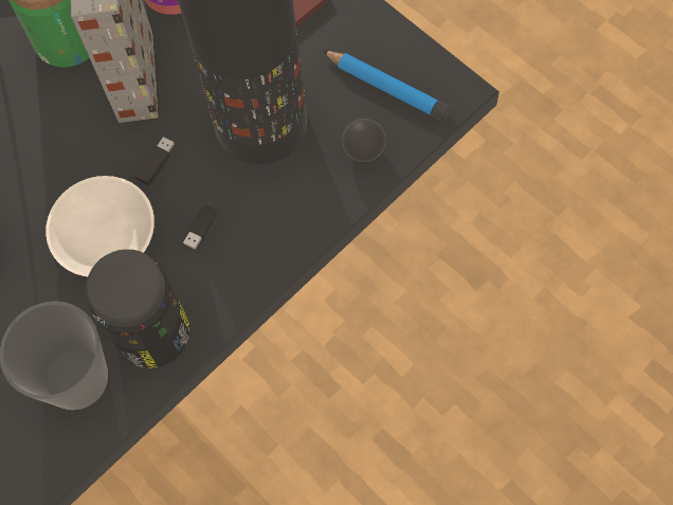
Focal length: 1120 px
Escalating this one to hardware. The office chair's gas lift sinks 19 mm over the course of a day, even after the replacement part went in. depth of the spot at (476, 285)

1691 mm

